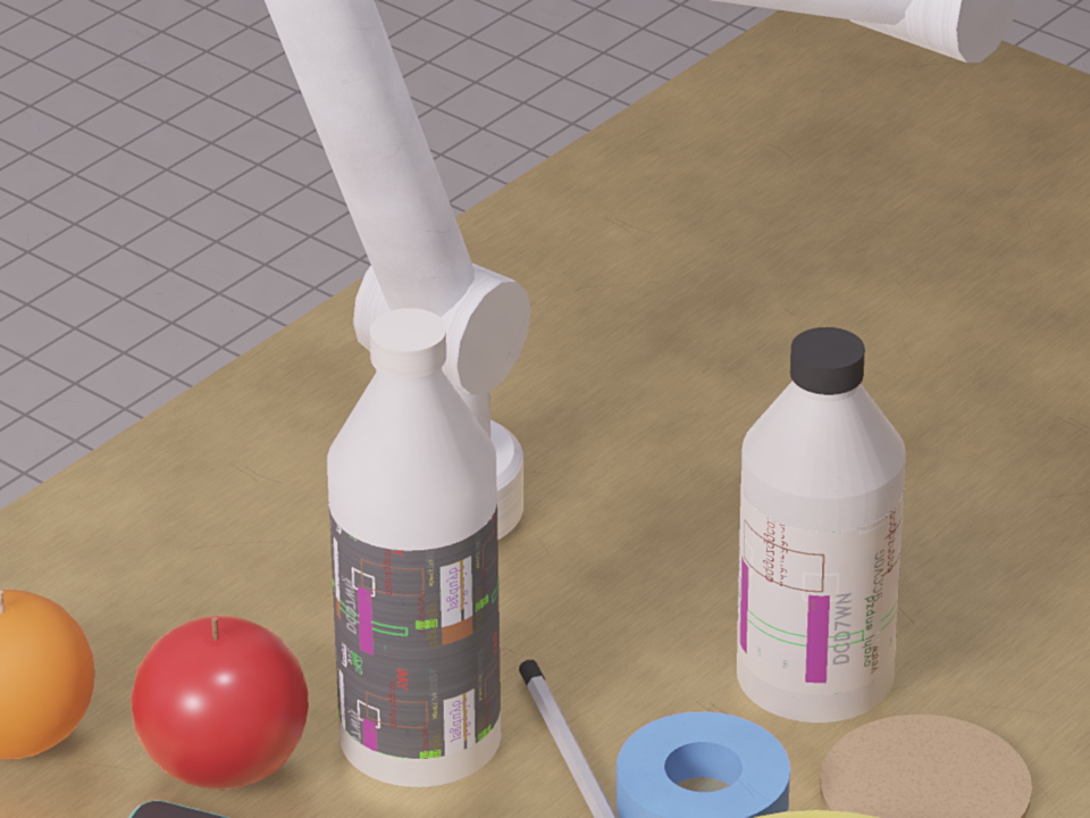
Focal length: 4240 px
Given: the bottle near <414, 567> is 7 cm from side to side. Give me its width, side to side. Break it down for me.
Real span: about 7.0 cm (from the question)
No estimate is needed, so the answer is 7.0 cm.
